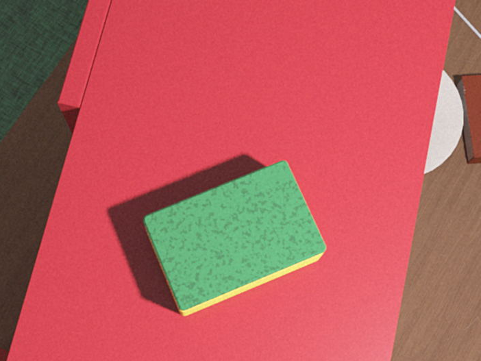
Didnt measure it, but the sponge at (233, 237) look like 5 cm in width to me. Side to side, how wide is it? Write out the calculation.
Distance ≈ 45.4 cm
Edges: (215, 187), (255, 285)
Apparent size = √((255 − 215)² + (285 − 187)²) = 106 px
Focal length ≈ 820 px
Physical size = distance × apparent size / focal length = 45.4 × 106 / 820 = 5.9 cm
